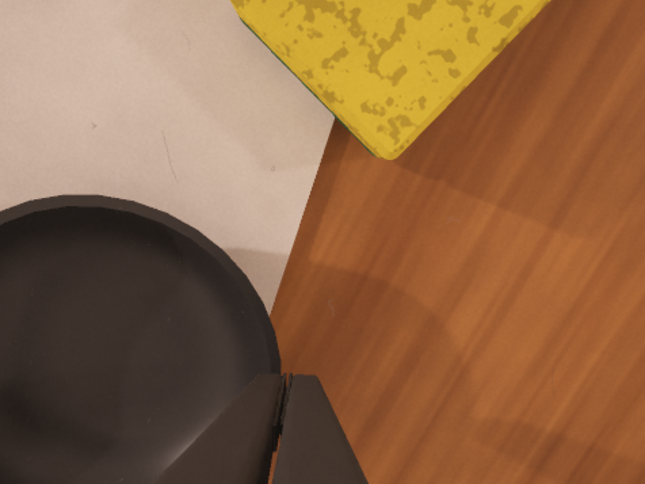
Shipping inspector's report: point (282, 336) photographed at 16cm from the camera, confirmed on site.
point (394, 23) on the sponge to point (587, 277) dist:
9cm
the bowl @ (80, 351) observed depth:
15cm
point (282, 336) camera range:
16cm
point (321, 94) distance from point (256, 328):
6cm
